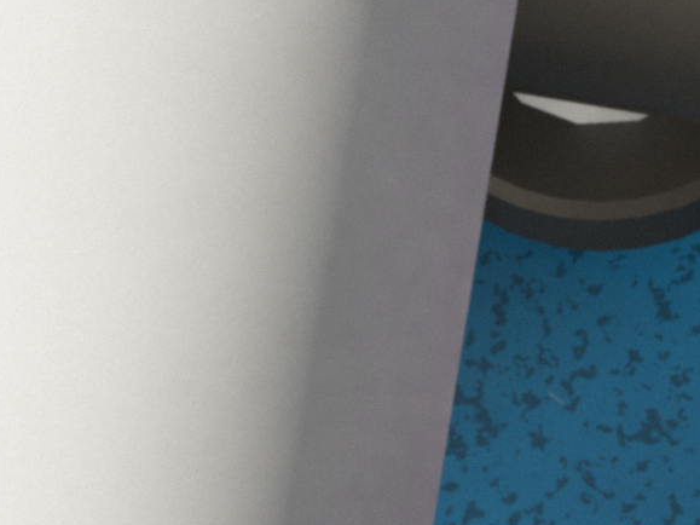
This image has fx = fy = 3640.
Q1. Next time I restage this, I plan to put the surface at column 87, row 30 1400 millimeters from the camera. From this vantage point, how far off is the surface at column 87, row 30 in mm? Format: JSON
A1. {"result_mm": 440}

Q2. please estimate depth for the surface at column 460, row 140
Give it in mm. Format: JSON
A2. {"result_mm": 458}

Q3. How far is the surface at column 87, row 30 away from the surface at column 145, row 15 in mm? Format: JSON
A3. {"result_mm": 7}

